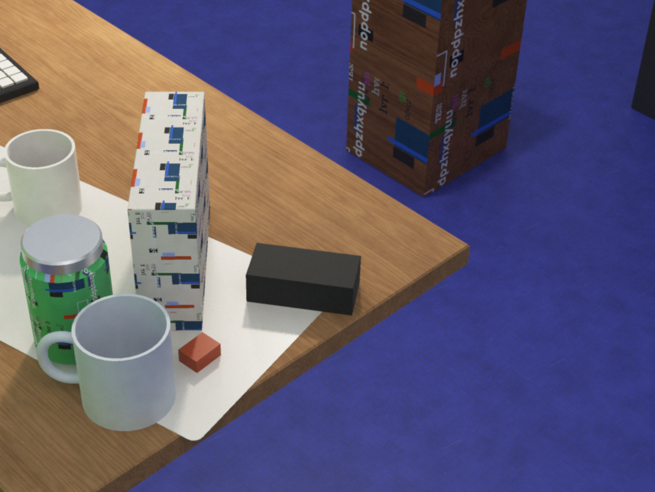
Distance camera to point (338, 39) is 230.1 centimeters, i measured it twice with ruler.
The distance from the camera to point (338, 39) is 230.1 centimeters.
